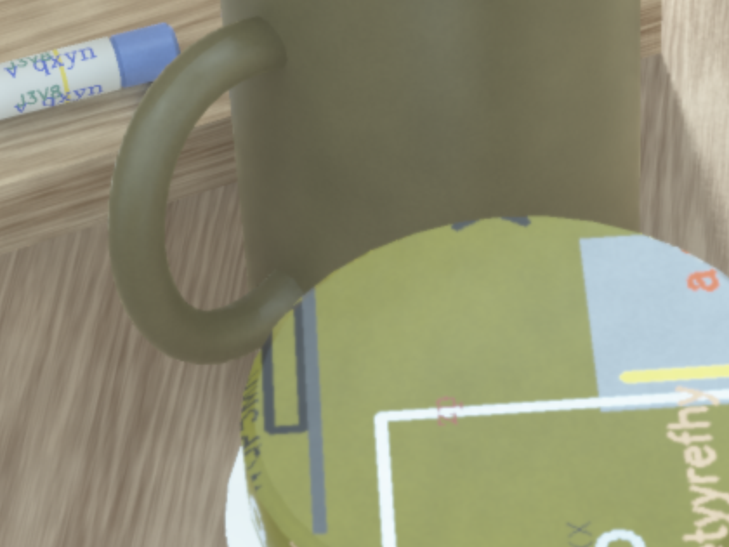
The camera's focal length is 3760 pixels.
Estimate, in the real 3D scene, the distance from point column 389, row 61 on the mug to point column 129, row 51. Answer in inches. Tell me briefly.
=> Approximately 4.6 inches.
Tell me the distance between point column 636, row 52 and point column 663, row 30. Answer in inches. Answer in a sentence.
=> They're about 4.3 inches apart.
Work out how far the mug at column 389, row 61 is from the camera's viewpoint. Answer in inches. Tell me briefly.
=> Close to 24.9 inches.
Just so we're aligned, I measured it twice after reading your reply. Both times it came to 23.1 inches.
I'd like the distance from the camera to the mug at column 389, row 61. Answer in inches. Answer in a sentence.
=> The answer is 23.1 inches.
